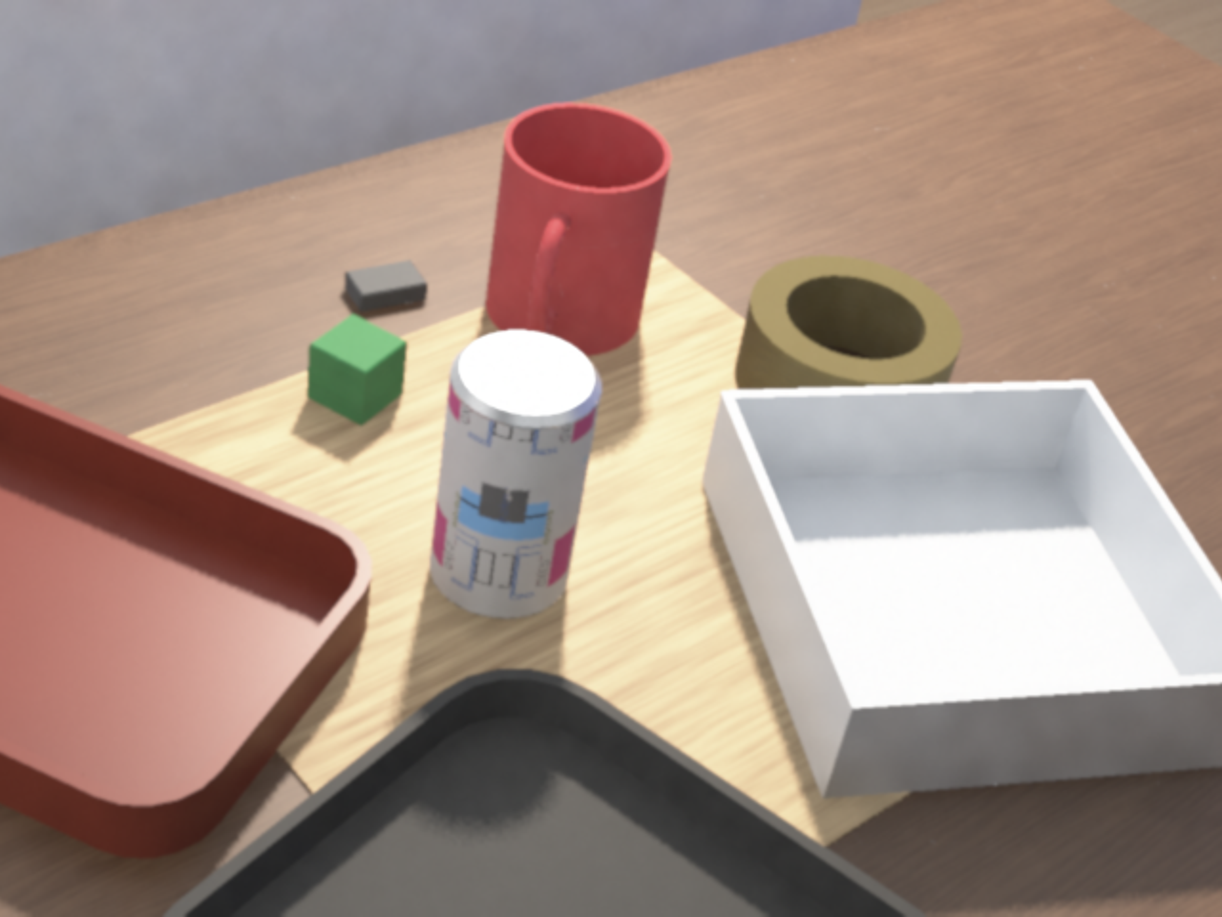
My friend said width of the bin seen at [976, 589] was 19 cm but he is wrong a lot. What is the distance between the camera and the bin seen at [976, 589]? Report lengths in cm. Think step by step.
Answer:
Physical size ~ 21.3 cm
Opposite edges: (747, 597), (1208, 560)
Size in pixels = sqrt((1208 - 747)**2 + (597 - 560)**2) = 462 px
Focal length ~ 1880 px
Depth = focal length * physical size / size in pixels = 1880 * 21.3 / 462 = 86.7 cm
